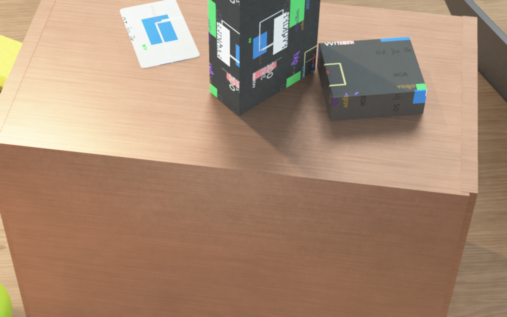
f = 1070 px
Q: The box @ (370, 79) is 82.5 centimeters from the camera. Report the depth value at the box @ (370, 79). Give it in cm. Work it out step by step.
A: Distance from the camera ≈ 82.5 cm (your figure)
No estimate is needed, so the answer is 82.5 cm.
